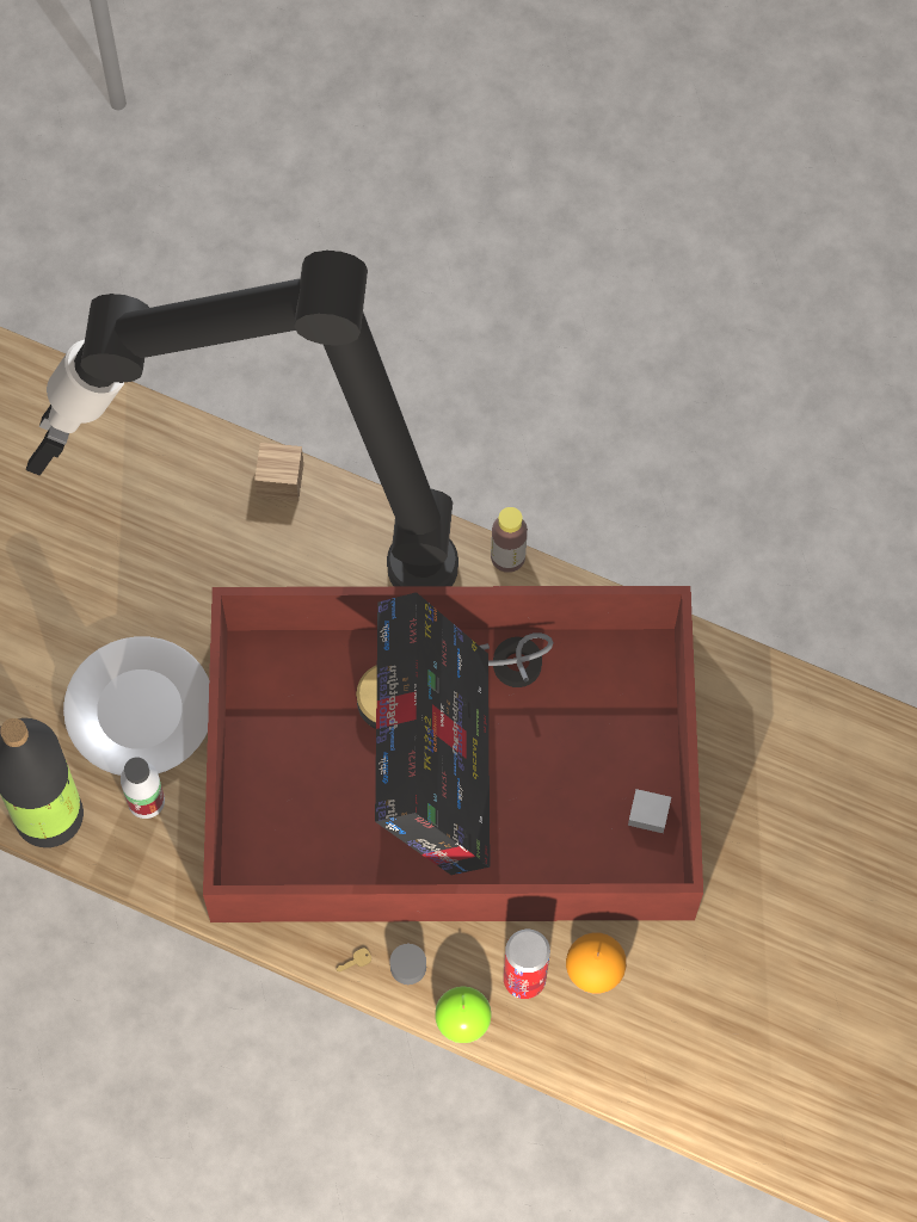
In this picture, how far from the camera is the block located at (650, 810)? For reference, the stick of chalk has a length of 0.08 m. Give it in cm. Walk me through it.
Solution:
Physical size: about 4.5 cm
Edges: (631, 807), (666, 815)
Size in the image = sqrt((666 - 631)^2 + (815 - 807)^2) = 36 px
Focal length: about 2750 px
Distance from the camera = focal length * physical size / size in the image = 2750 * 4.5 / 36 = 343.8 cm
